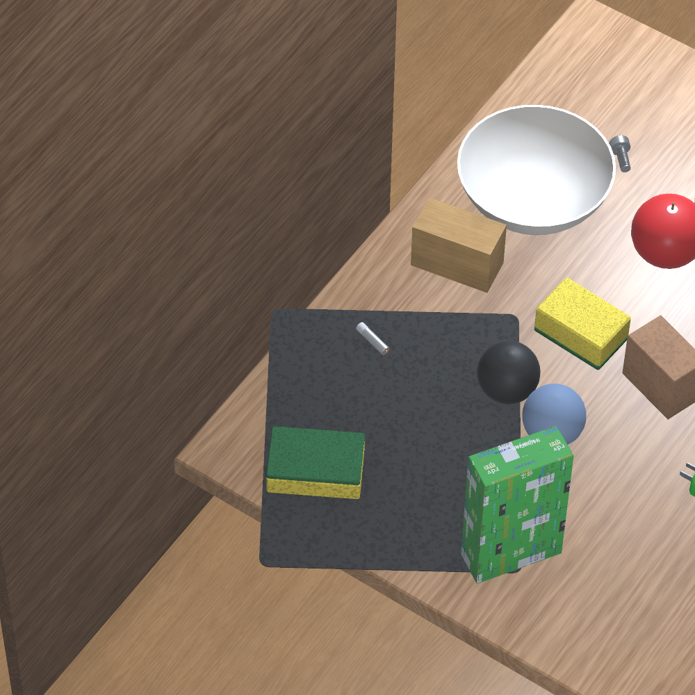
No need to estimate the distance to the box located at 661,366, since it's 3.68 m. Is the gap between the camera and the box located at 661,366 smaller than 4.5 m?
yes
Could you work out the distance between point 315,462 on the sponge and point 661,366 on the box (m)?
roughly 0.44 m
